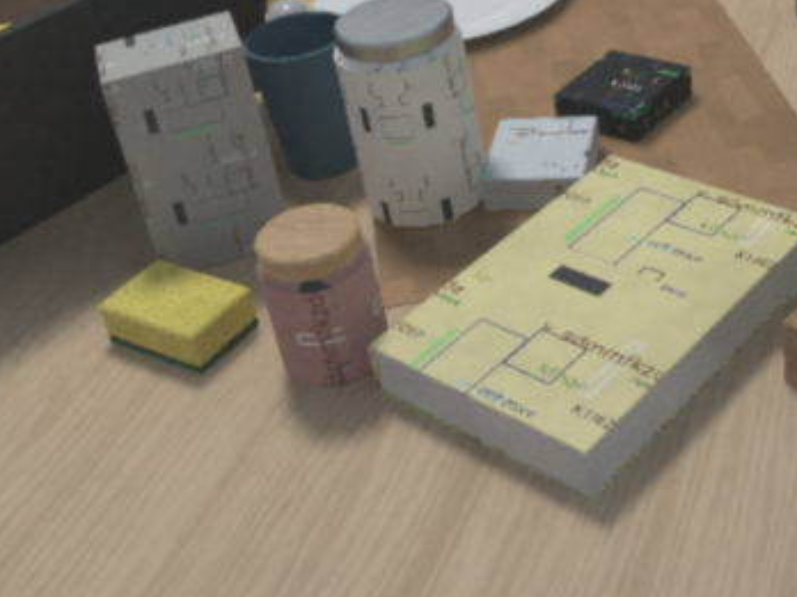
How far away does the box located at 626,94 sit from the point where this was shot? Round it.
1.01 m
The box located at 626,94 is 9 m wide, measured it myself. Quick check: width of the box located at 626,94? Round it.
Roughly 0.08 m. The 9 m figure must have the wrong number or unit.
